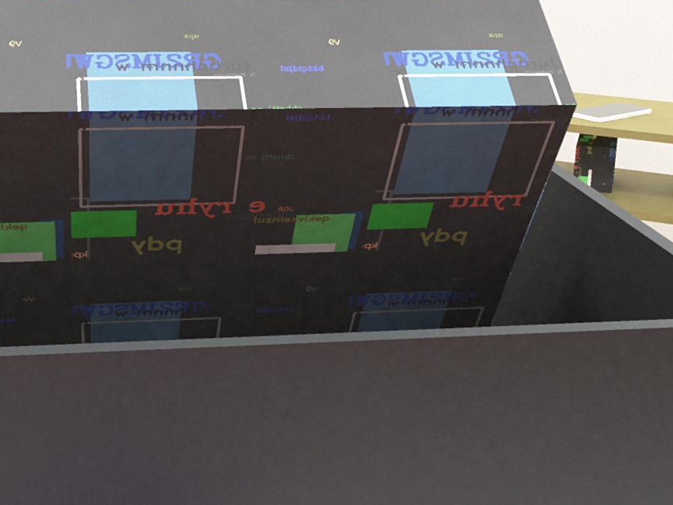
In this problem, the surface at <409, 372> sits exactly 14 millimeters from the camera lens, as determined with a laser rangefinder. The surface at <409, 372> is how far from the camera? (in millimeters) Roughly 363 millimeters. The 14 millimeters figure must have the wrong number or unit.
